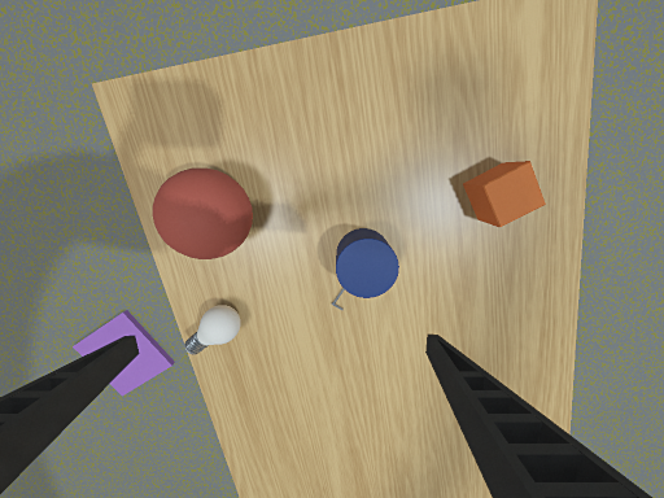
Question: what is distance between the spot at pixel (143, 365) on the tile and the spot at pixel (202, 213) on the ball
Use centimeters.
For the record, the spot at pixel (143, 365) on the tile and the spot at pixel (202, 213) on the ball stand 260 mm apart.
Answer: 26 centimeters.

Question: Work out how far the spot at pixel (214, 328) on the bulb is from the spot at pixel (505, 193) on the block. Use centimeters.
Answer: 31.8 centimeters.

